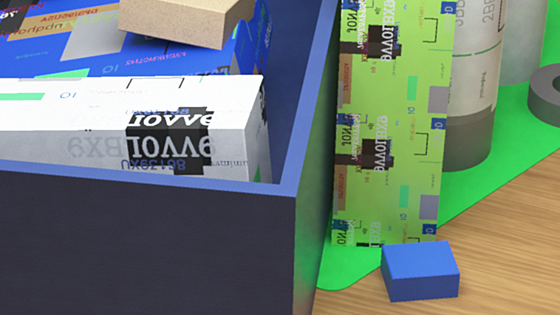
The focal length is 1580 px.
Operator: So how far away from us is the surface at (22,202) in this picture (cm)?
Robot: Roughly 84.1 centimeters.
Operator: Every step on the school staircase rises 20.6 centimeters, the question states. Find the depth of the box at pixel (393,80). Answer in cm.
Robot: Maybe 98.3 centimeters.
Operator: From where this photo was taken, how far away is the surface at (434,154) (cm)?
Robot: Close to 101.2 centimeters.
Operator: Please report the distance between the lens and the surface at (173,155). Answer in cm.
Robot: That's 89 centimeters.
